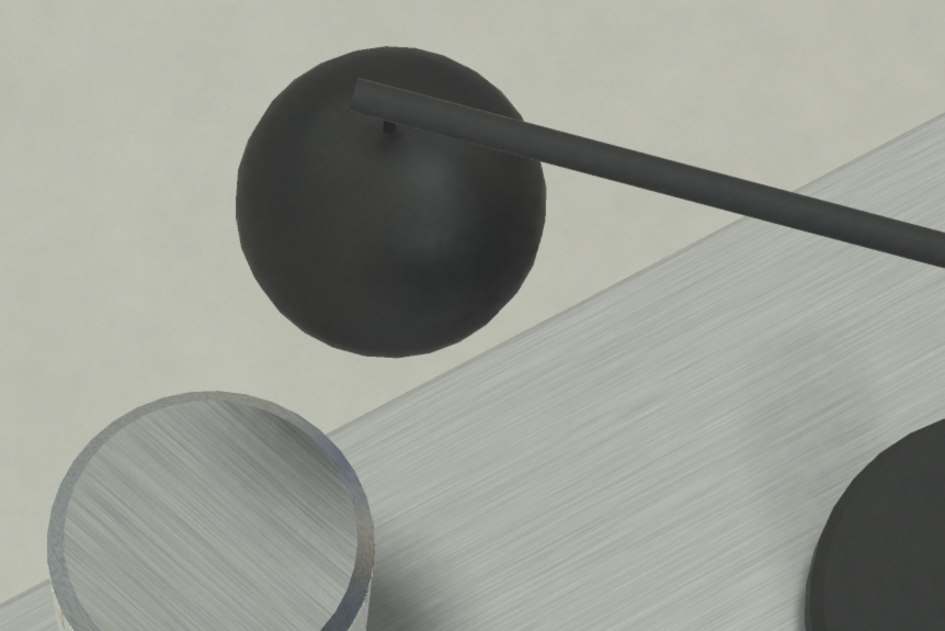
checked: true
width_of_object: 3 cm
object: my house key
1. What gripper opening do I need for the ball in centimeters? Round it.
6 cm
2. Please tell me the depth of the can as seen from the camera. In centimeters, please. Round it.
71 cm
